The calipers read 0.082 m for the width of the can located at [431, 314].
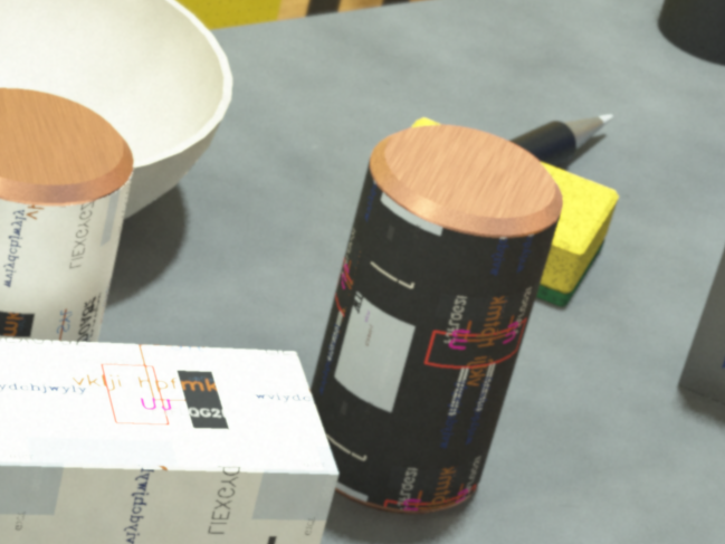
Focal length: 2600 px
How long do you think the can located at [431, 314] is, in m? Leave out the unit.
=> 0.17
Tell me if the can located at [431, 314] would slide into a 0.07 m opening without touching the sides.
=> no
